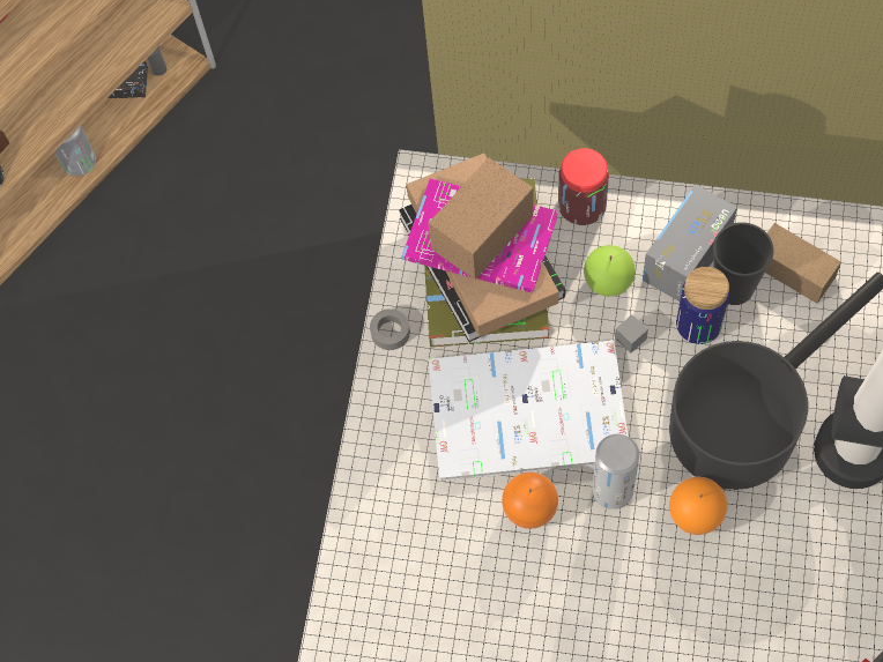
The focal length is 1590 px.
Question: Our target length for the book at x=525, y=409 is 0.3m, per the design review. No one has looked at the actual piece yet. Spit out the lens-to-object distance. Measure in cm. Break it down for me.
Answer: Actual size ≈ 24.8 cm
Edges: (433, 420), (622, 401)
Size in the image = √((622 - 433)² + (420 - 401)²) = 190 px
Distance = focal length · actual size / size in the image = 1590 · 24.8 / 190 = 207.5 cm
